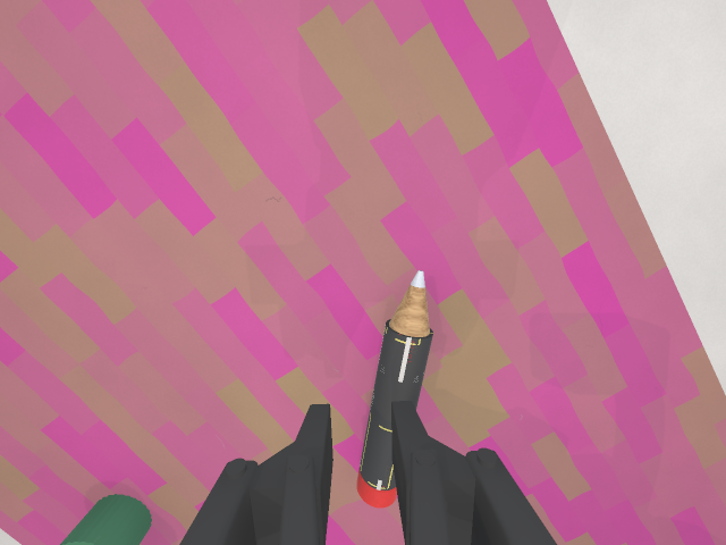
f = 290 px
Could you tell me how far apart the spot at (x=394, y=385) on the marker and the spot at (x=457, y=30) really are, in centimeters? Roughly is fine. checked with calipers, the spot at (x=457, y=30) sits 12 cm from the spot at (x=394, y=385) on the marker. 12
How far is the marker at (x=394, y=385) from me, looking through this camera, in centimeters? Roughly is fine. 10
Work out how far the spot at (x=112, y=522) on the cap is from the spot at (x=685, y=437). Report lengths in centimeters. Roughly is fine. 25
